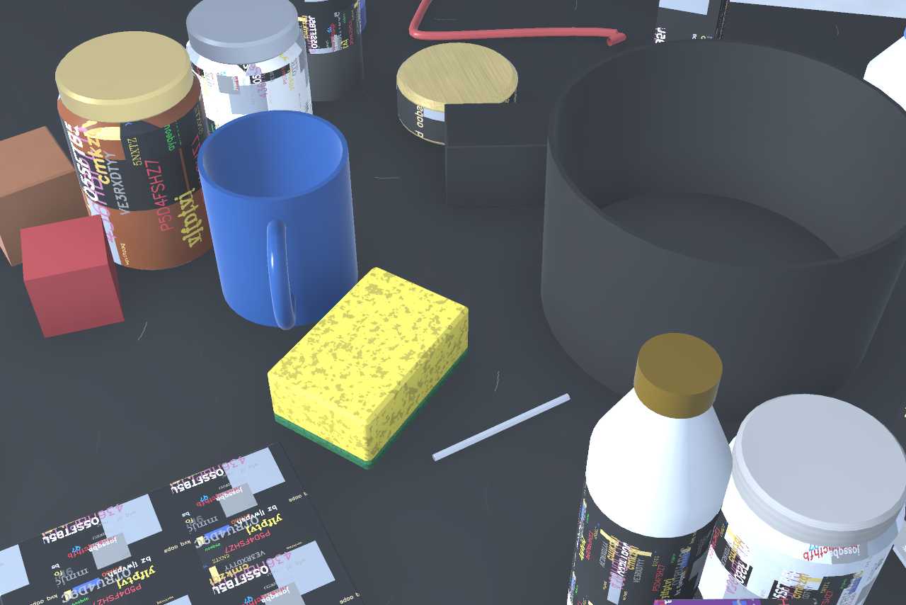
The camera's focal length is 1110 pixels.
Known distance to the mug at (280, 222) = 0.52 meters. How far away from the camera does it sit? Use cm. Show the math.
Depth = 52.0 cm (as stated)
So the depth is 52.0 cm.
